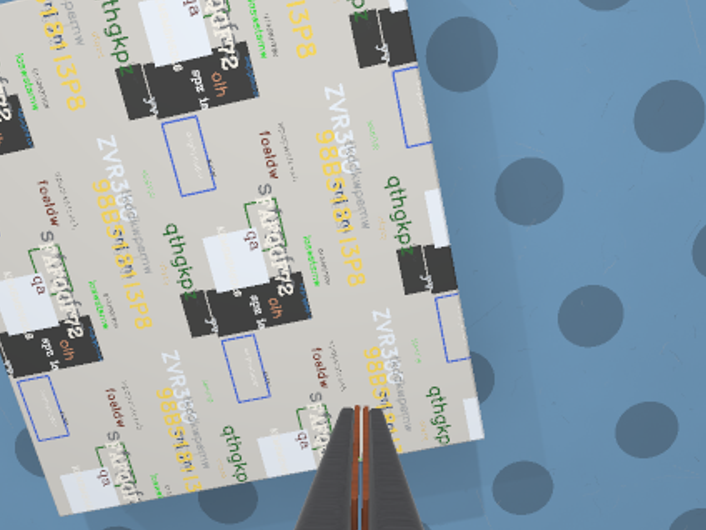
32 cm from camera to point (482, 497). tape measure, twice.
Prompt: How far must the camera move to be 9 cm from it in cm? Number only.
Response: 23

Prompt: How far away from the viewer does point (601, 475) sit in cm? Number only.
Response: 31.7

